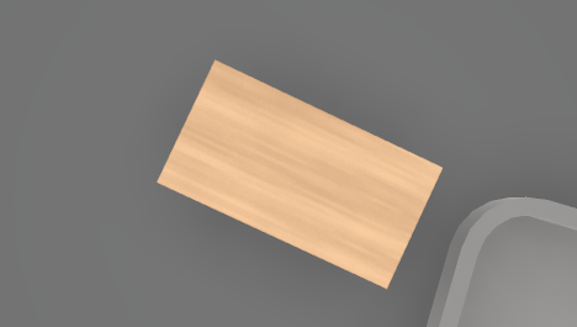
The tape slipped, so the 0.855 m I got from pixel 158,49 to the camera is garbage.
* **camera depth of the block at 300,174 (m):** 0.254
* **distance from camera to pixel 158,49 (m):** 0.326
